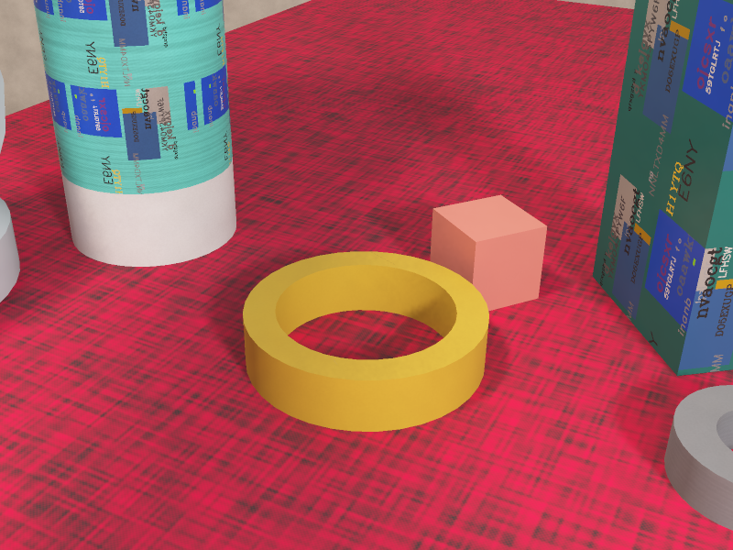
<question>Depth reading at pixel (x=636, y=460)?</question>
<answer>Somewhere near 13.1 in.</answer>
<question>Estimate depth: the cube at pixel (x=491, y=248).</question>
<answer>I'd say 16 in.</answer>
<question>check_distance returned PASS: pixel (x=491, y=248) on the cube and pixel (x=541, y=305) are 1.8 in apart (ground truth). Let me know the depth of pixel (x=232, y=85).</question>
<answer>It's 29.8 in away.</answer>
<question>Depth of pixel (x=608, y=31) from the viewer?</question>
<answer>It's 36.8 in away.</answer>
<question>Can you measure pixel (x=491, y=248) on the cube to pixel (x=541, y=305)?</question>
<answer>1.8 in</answer>
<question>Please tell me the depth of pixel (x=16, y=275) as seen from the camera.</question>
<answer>It's 18 in away.</answer>
